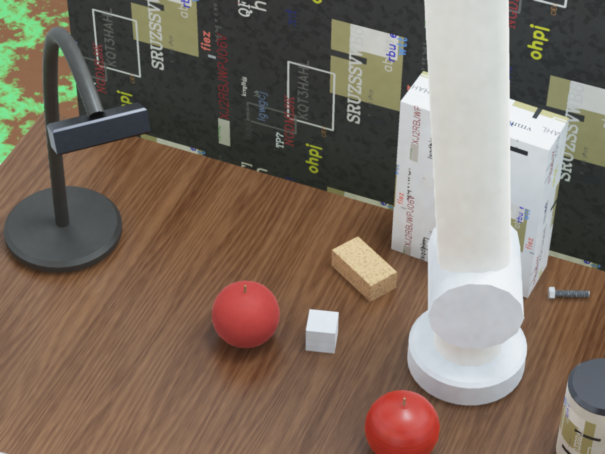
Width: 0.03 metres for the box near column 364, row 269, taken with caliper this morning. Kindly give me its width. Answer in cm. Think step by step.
Real size ≈ 3.0 cm (as stated)
So the width is 3.0 cm.
